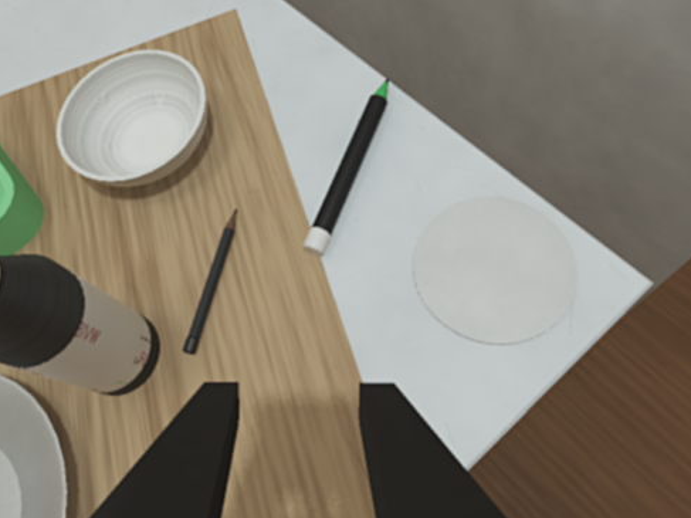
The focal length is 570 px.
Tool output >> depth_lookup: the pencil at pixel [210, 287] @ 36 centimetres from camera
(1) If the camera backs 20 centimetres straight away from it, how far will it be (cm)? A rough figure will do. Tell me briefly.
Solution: It works out to 56 centimetres.
